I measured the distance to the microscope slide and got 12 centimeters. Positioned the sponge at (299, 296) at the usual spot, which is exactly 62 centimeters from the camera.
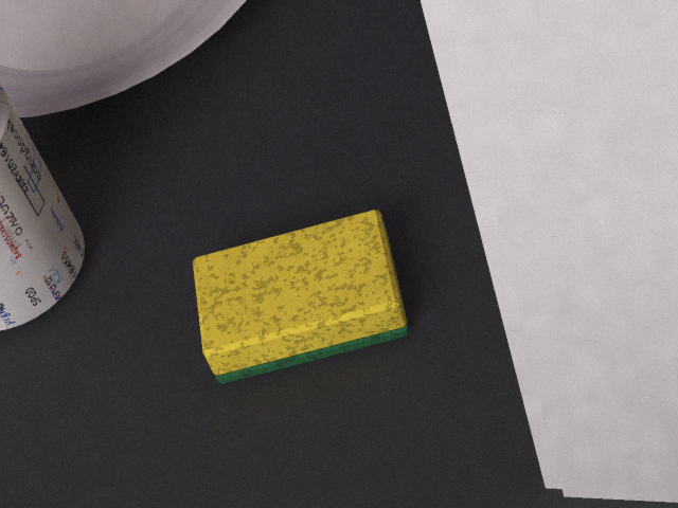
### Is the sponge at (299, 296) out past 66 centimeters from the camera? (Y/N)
N

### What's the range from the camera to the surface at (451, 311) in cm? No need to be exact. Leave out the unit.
63

